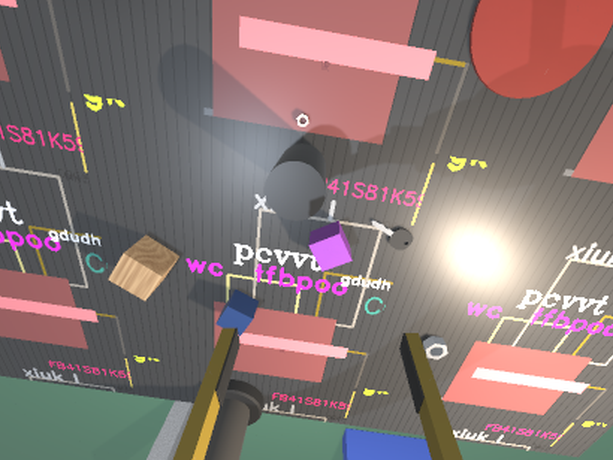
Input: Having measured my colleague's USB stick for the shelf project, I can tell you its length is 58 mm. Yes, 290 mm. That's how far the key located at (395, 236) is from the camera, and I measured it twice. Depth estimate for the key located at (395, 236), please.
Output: 290 mm
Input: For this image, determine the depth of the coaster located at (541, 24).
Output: 216 mm
